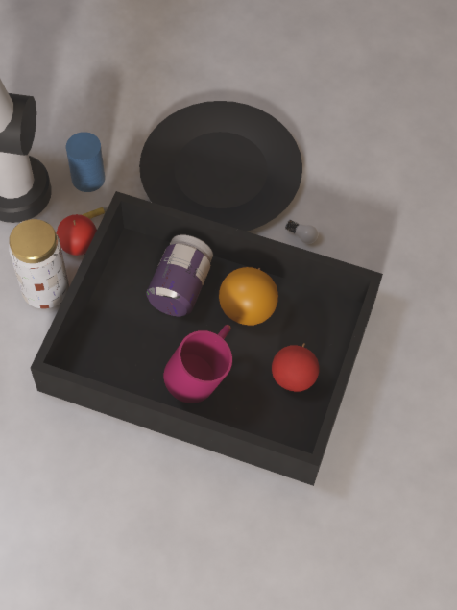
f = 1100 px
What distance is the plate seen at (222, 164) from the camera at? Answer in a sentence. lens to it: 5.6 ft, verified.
The camera is separated from the plate seen at (222, 164) by 5.6 ft.
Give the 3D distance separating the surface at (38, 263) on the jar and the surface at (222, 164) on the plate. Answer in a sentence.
The surface at (38, 263) on the jar and the surface at (222, 164) on the plate are 1.2 ft apart.
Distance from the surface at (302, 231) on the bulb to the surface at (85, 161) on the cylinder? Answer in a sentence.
Going straight from the surface at (85, 161) on the cylinder to the surface at (302, 231) on the bulb covers 1.1 ft.
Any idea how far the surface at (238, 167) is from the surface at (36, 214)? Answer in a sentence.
Measured point to point, the surface at (238, 167) and the surface at (36, 214) are 1.1 ft apart.
